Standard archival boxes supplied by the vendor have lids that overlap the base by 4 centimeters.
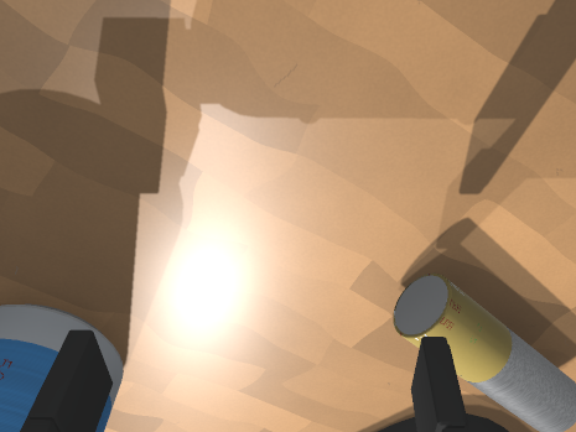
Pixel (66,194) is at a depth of 14 centimeters.
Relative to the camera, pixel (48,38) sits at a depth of 12 centimeters.
